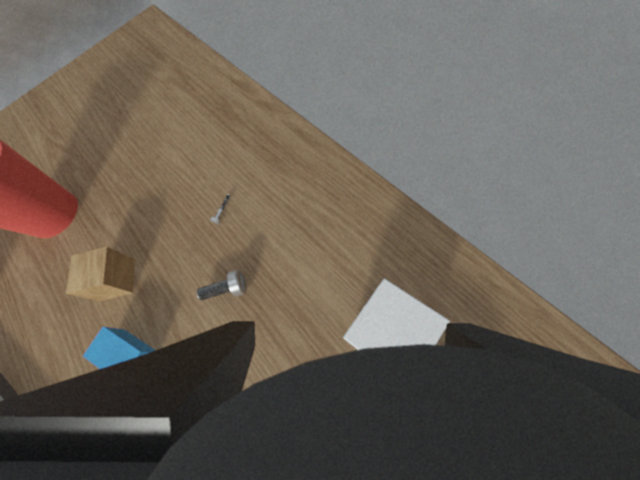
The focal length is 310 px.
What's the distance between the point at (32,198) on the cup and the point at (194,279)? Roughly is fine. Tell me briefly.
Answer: Around 18 centimeters, point to point.
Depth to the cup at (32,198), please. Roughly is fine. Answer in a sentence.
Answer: It's roughly 30 centimeters from the lens.
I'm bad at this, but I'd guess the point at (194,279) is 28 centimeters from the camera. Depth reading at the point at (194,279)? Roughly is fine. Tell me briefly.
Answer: Roughly 29 centimeters from the viewpoint.
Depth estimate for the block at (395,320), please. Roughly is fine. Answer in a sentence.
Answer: It's roughly 20 centimeters from the lens.
